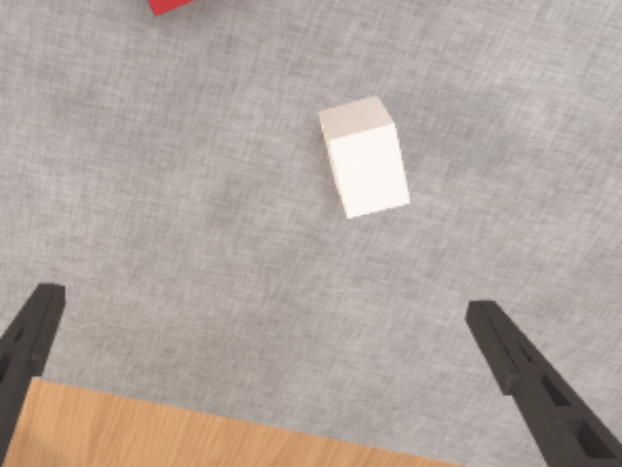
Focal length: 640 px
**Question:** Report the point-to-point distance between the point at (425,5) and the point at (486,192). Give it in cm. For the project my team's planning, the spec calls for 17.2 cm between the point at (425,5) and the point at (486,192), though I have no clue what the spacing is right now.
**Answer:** 13.1 cm

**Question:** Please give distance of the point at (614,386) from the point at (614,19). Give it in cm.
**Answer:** 28.6 cm

